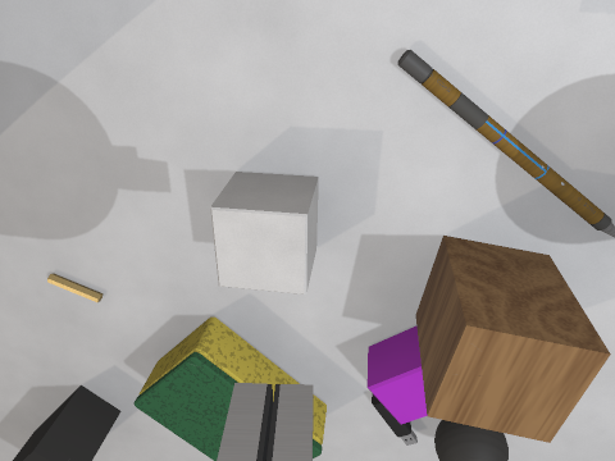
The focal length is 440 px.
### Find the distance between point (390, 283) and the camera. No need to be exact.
10 inches

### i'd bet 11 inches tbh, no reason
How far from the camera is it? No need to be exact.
10 inches

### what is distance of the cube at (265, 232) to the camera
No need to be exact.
8 inches

